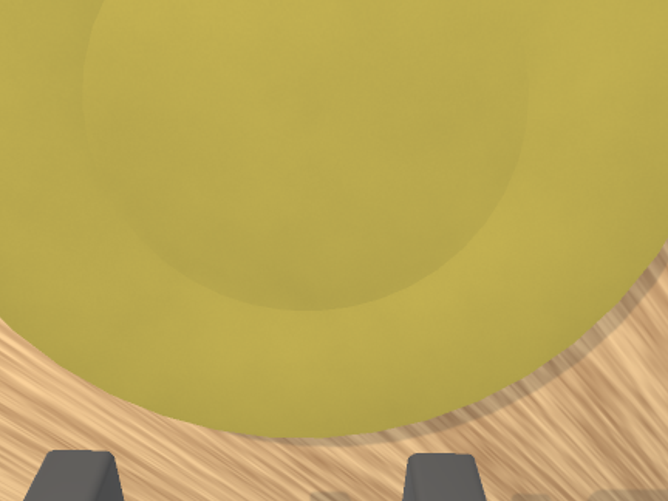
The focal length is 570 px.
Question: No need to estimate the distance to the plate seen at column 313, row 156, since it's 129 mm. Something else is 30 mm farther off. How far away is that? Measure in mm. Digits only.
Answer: 159

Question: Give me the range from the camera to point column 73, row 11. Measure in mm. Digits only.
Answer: 109

